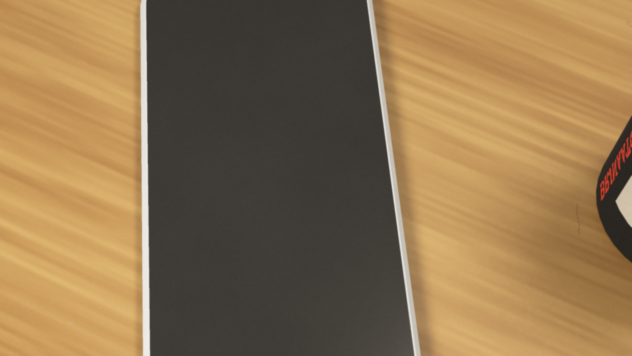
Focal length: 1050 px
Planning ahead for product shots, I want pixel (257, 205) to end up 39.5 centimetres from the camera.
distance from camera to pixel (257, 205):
30.9 centimetres
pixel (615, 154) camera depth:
30.1 centimetres
